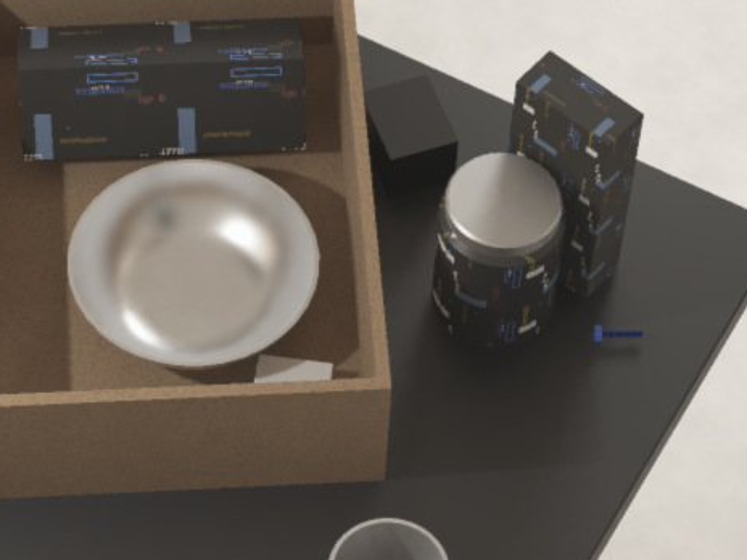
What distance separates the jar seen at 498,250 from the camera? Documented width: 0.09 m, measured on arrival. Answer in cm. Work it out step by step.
Actual size ≈ 9.0 cm (your figure)
Opposite edges: (437, 244), (559, 256)
Size in pixels = √((559 - 437)² + (256 - 244)²) = 123 px
Focal length ≈ 3260 px
Depth = focal length × actual size / size in pixels = 3260 × 9.0 / 123 = 238.5 cm
